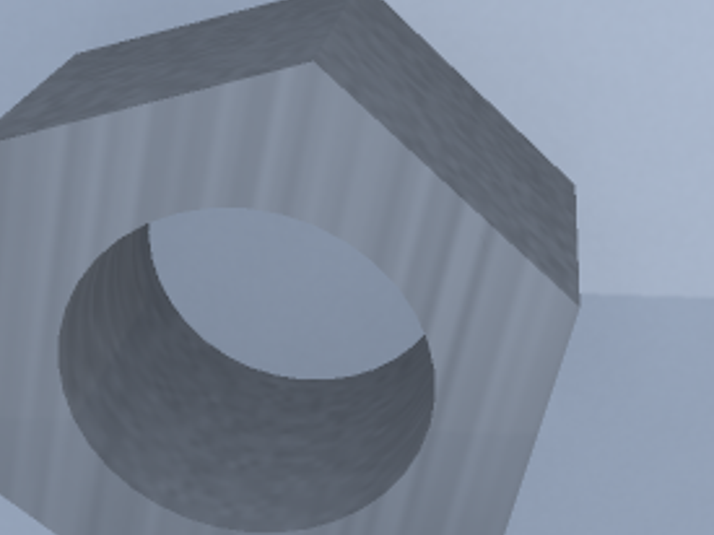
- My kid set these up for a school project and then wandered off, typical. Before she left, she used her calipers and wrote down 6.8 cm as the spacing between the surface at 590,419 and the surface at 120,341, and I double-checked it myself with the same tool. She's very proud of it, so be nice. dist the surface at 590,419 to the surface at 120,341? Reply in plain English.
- A string stretched from the surface at 590,419 to the surface at 120,341 would measure 6.8 cm.
